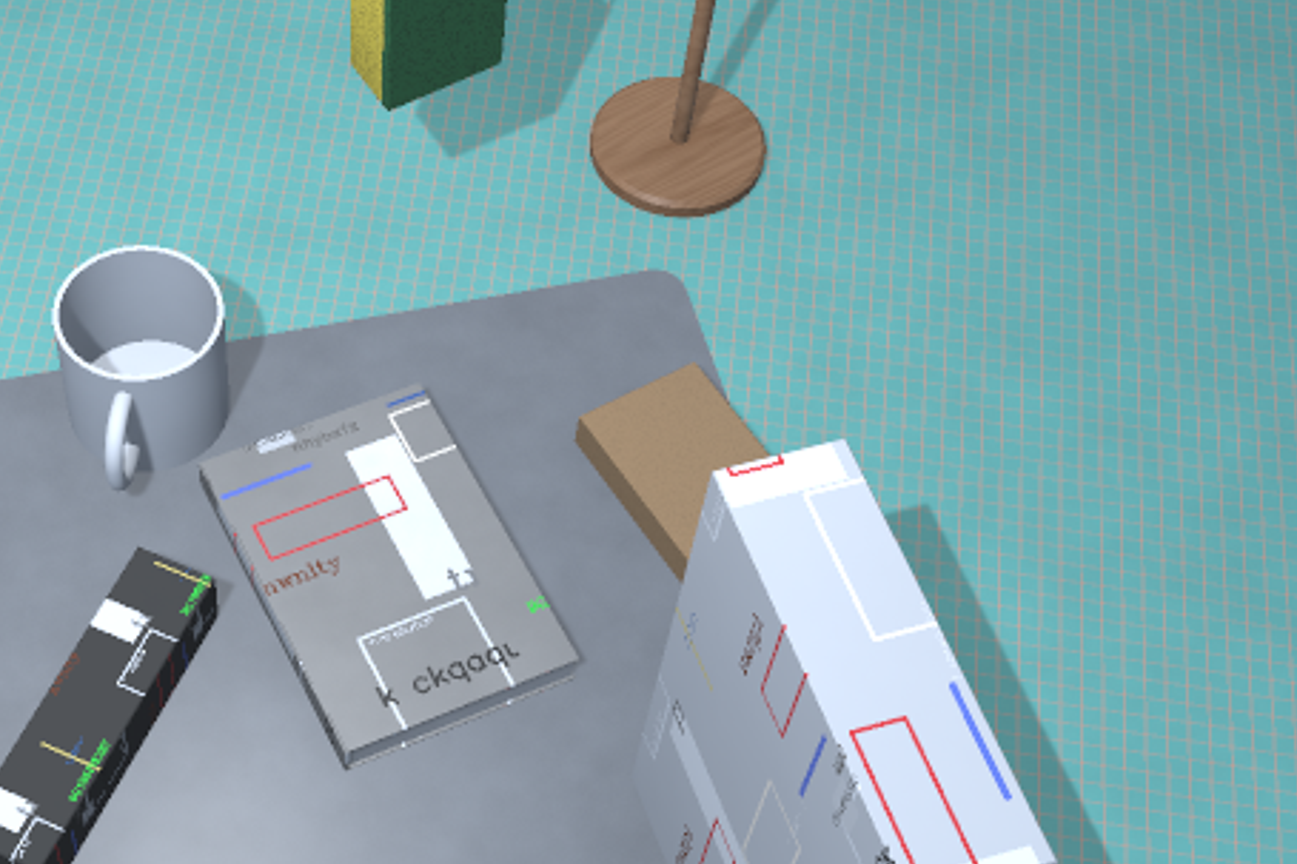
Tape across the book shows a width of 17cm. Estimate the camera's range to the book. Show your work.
Actual size = 17.0 cm (as stated)
Edge pixels: (275, 626), (494, 516)
Apparent size = sqrt((494 - 275)^2 + (626 - 516)^2) = 245 px
Focal length ≈ 2220 px
Distance = focal length * actual size / apparent size = 2220 * 17.0 / 245 = 154.0 cm
